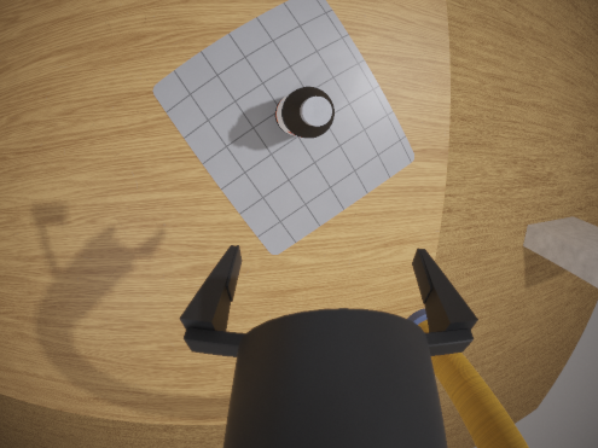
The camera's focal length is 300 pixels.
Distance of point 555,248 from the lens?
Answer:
Around 142.8 centimetres
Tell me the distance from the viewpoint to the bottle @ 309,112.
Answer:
Around 27.3 centimetres
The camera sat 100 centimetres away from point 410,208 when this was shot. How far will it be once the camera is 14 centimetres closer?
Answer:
86 centimetres
